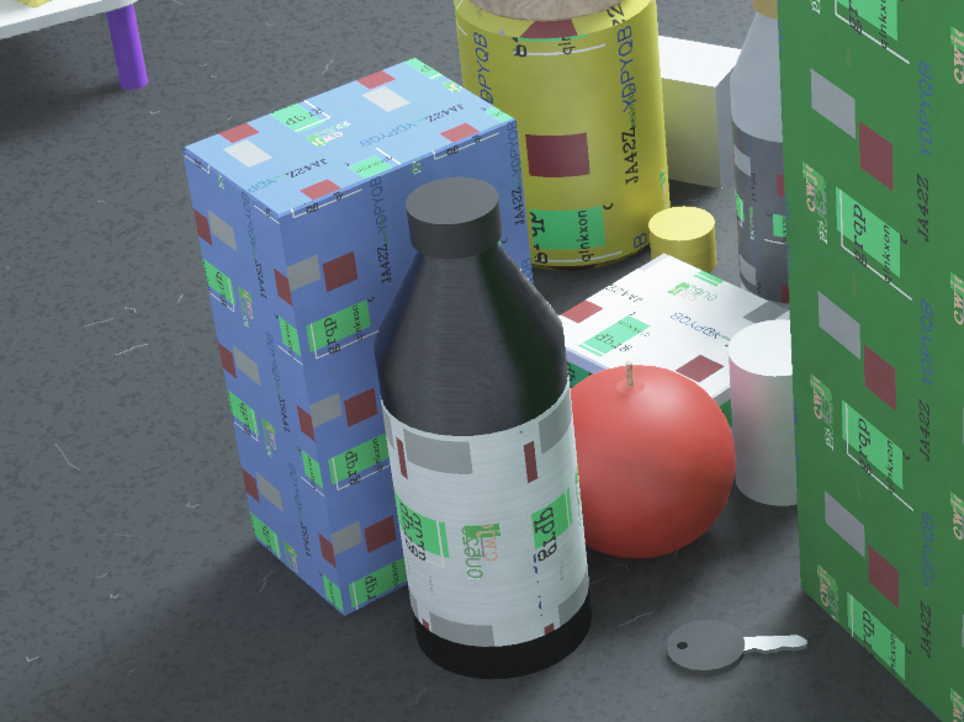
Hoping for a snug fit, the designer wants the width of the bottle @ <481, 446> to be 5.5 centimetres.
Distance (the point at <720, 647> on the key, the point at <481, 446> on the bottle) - 12.3 centimetres.
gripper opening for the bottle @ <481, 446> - 6.2 centimetres.
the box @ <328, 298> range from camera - 92.1 centimetres.
